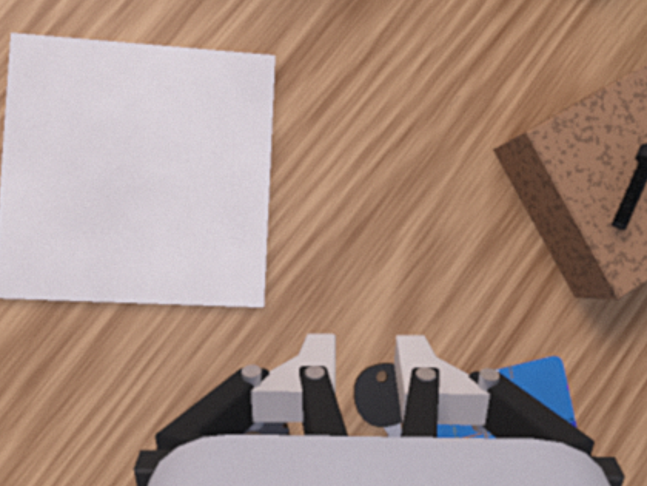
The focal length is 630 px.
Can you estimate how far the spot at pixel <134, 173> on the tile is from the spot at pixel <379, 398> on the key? 112 millimeters
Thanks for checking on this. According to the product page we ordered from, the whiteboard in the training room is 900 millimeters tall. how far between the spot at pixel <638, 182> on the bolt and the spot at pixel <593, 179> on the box 13 millimeters
